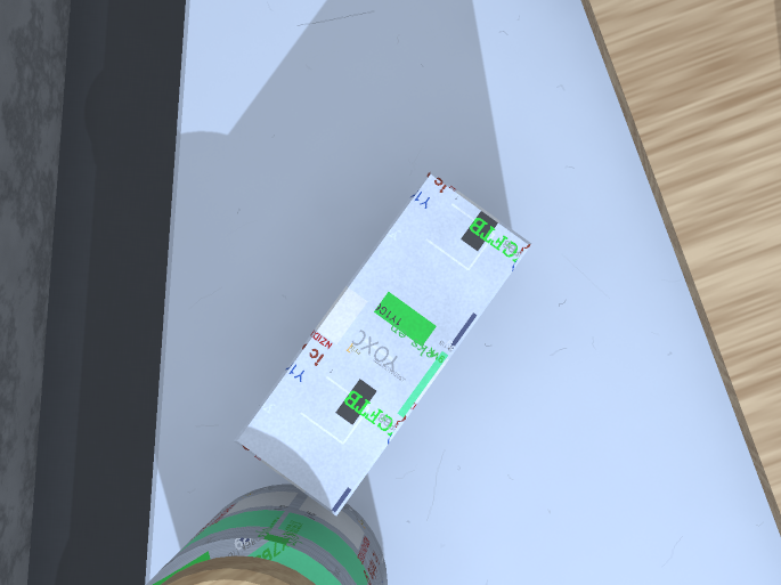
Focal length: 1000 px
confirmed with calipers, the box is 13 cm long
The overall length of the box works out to 13 cm.
